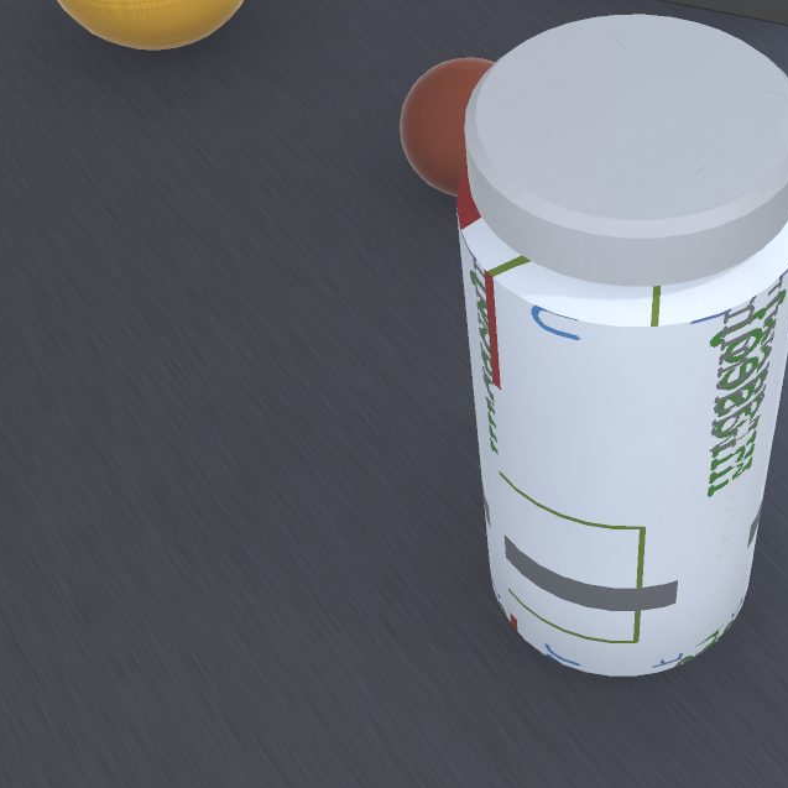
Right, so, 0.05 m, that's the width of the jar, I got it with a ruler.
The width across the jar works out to 0.05 m.
